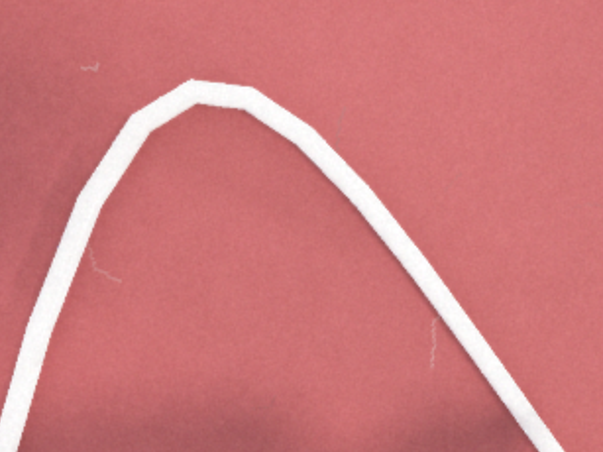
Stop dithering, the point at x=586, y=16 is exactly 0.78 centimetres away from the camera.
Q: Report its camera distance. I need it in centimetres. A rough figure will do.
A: About 14 centimetres, going by the photo. Is 0.78 centimetres a typo?
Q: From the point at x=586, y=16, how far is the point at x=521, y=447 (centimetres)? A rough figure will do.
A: about 8 centimetres
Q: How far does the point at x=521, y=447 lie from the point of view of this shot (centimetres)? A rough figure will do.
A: about 15 centimetres
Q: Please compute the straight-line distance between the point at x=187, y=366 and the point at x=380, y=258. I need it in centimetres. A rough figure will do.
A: about 4 centimetres
